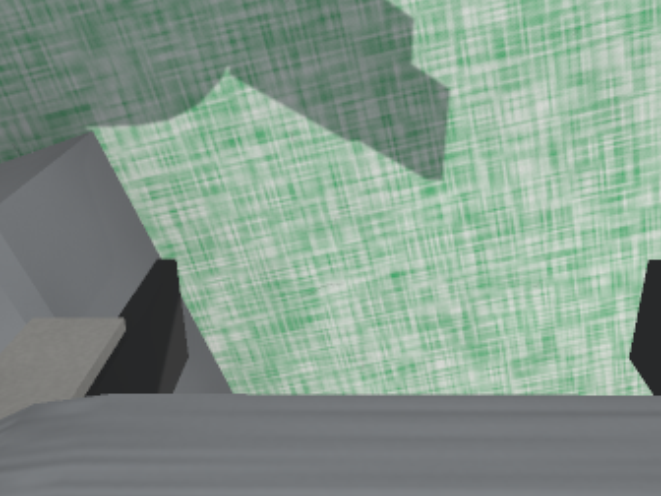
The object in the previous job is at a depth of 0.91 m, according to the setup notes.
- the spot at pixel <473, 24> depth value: 0.137 m
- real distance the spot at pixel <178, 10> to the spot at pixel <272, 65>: 0.023 m
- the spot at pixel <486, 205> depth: 0.156 m
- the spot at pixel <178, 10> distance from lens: 0.137 m
